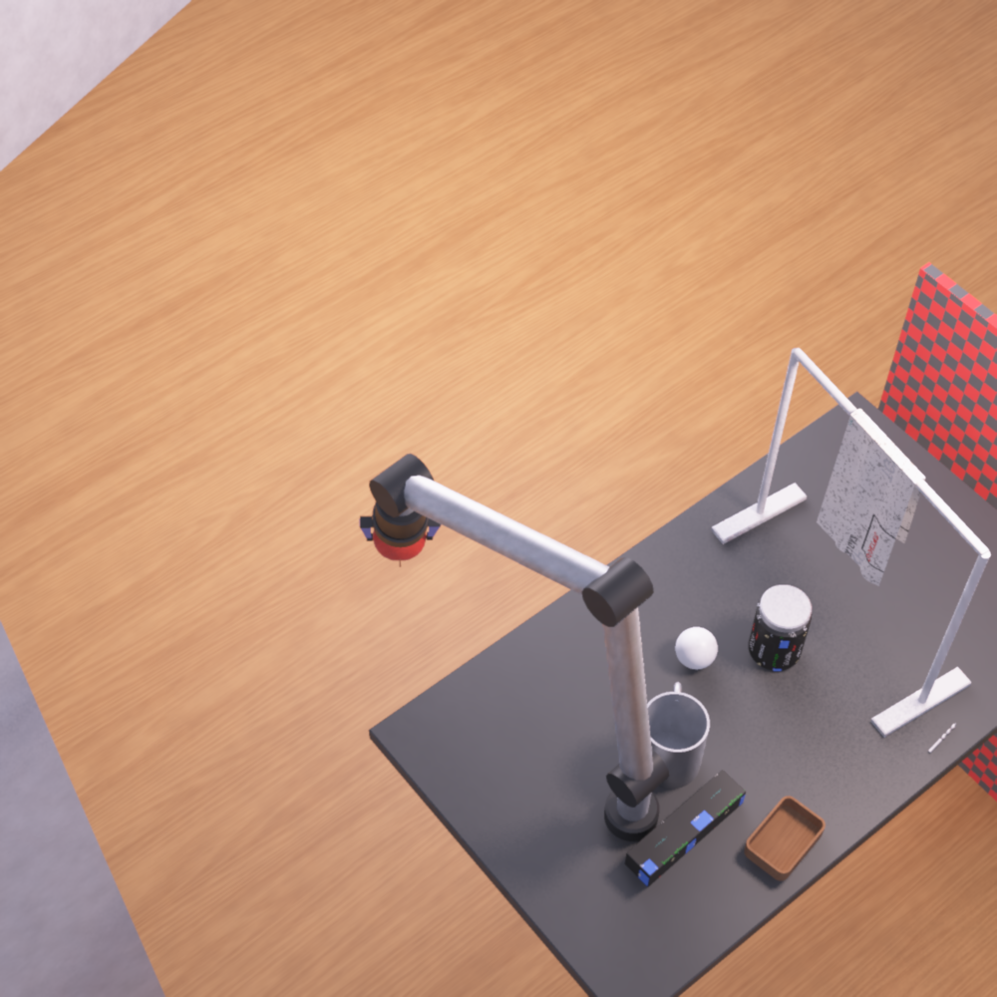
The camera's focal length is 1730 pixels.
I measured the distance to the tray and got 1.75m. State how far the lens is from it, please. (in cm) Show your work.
Distance ≈ 175.0 cm (as stated)
So the depth is 175.0 cm.
